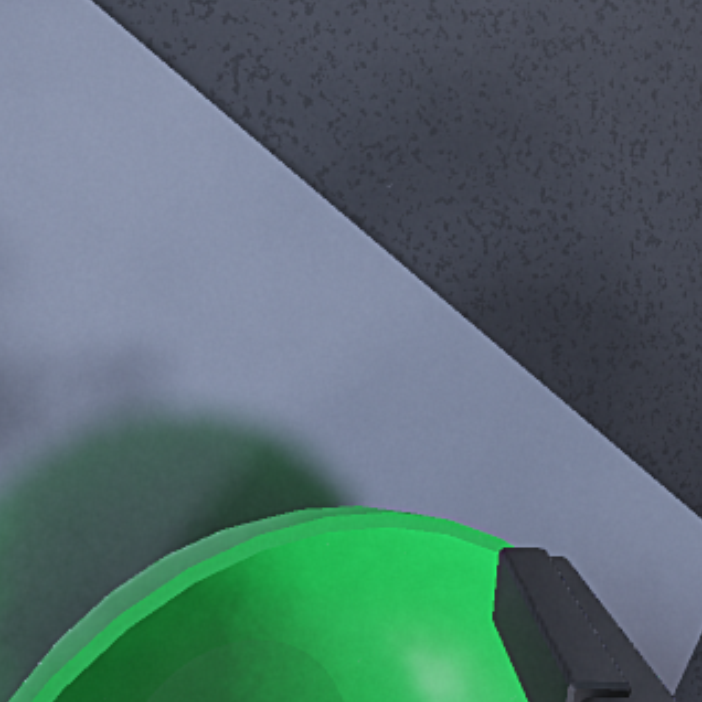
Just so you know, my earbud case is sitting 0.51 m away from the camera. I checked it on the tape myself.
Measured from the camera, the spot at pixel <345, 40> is 0.22 m away.
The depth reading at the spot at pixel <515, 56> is 0.24 m.
